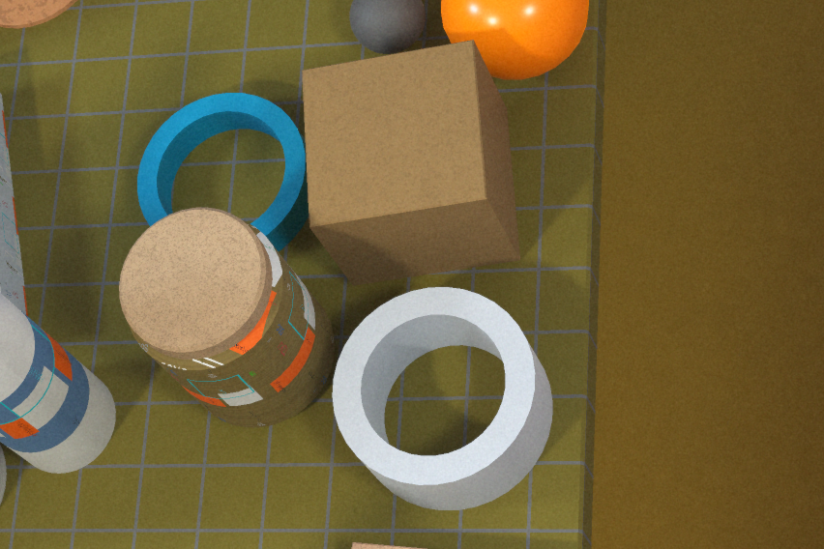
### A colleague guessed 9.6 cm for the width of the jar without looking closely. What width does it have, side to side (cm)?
around 8.1 cm

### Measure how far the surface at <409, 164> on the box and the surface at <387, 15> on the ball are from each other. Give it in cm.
around 12.6 cm

